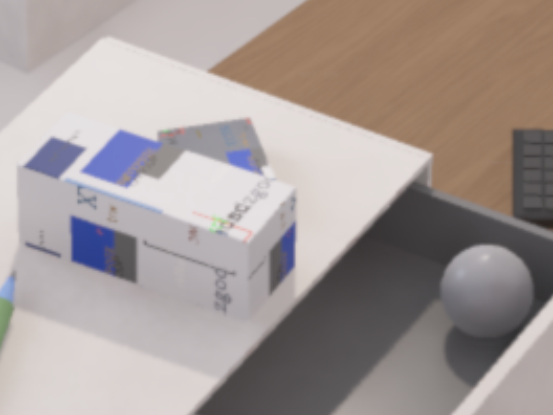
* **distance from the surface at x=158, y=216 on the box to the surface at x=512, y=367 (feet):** 0.9
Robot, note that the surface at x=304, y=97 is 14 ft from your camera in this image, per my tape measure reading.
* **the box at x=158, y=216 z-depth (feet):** 10.7
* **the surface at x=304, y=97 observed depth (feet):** 14
